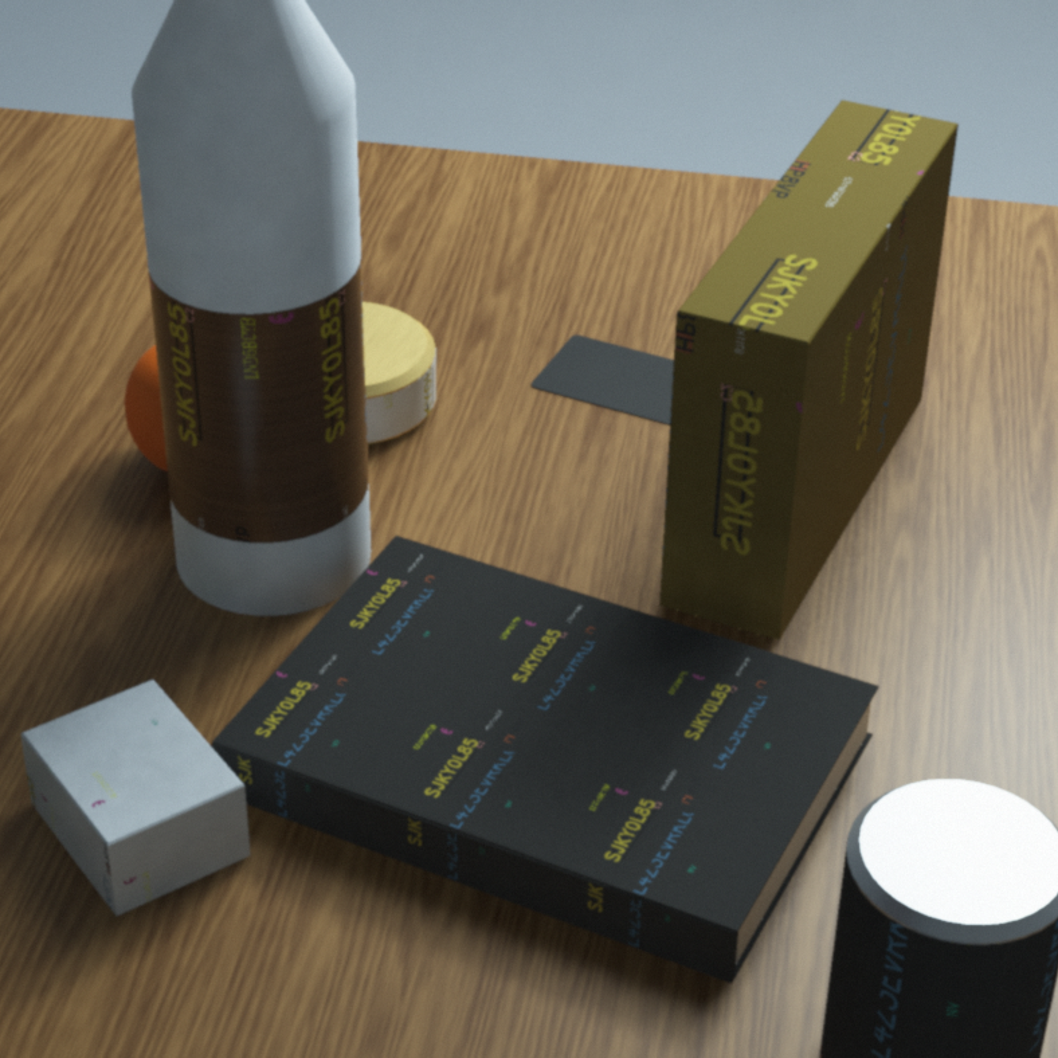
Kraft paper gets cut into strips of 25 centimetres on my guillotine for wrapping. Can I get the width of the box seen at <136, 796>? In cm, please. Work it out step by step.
Distance ~ 91.9 cm
Edges: (52, 832), (218, 756)
Size in the image = sqrt((218 - 52)**2 + (832 - 756)**2) = 183 px
Focal length ~ 2390 px
Actual size = distance * size in the image / focal length = 91.9 * 183 / 2390 = 7.0 cm
